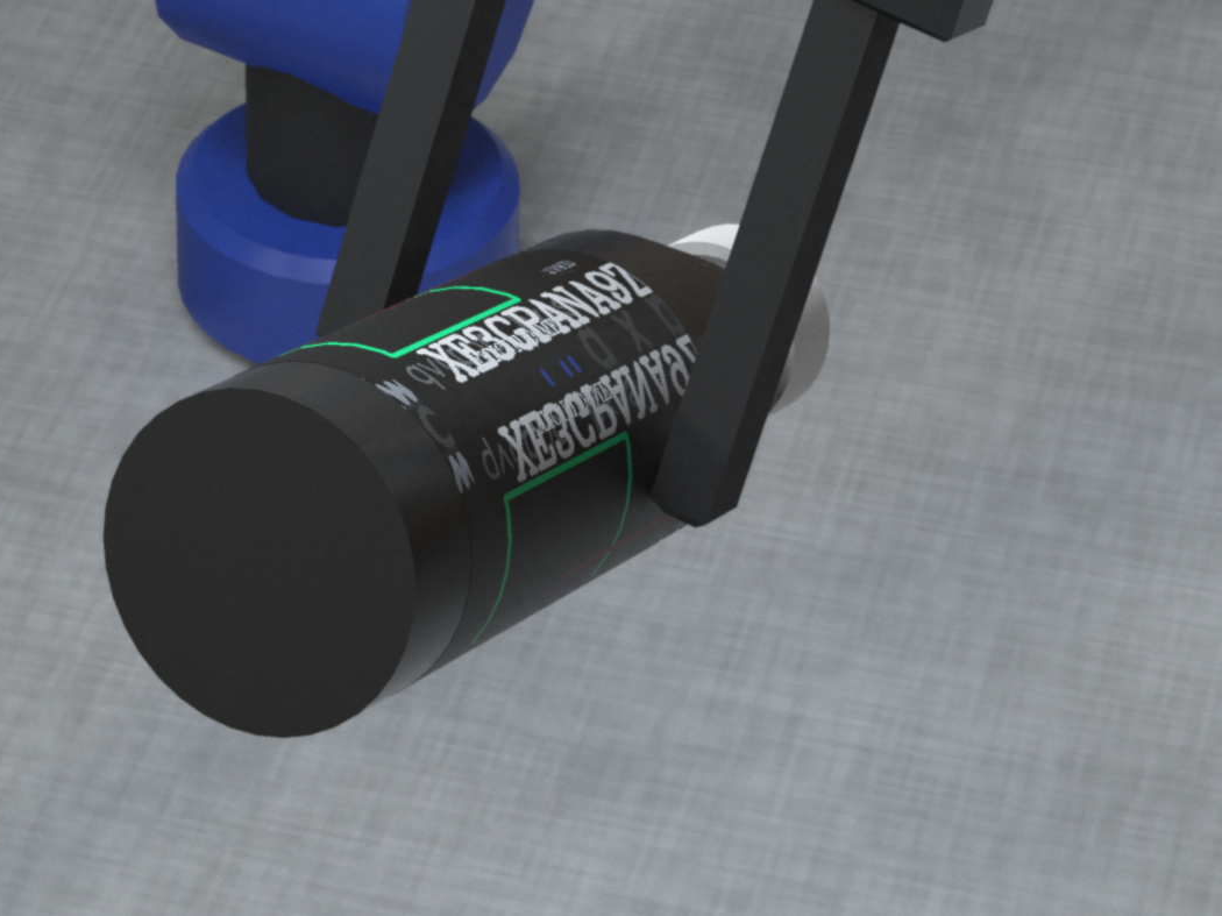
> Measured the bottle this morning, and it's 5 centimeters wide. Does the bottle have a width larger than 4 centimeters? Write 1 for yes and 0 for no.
1
